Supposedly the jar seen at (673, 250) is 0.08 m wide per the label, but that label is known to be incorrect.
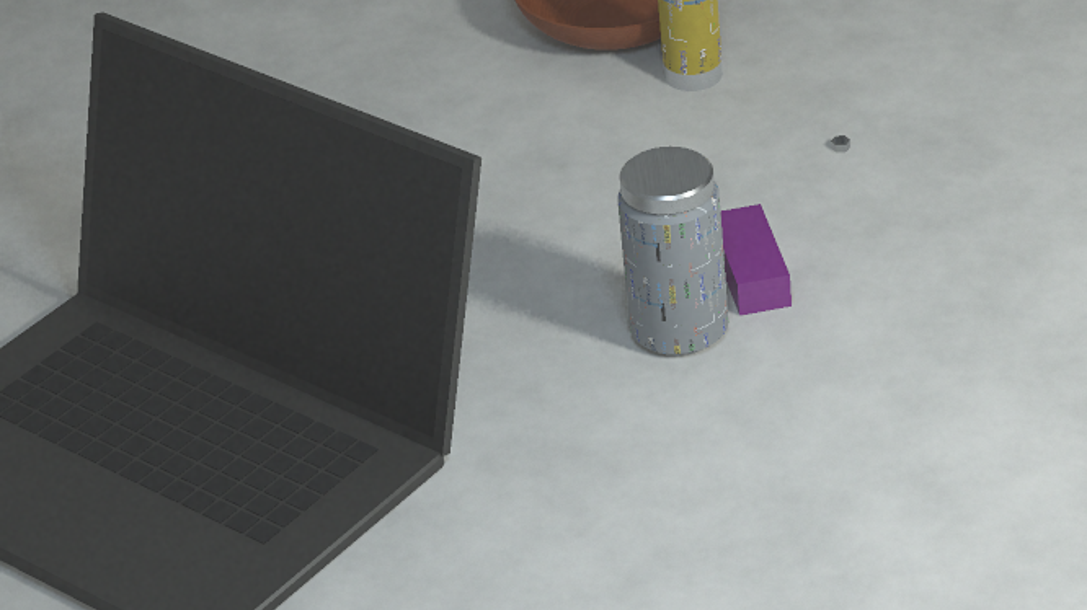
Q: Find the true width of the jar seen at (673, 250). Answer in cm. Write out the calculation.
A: Distance from the camera ≈ 215.6 cm
Edges: (623, 254), (722, 247)
Span in pixels = √((722 − 623)² + (254 − 247)²) = 99 px
Focal length ≈ 3190 px
True span = distance from the camera × span in pixels / focal length = 215.6 × 99 / 3190 = 6.7 cm
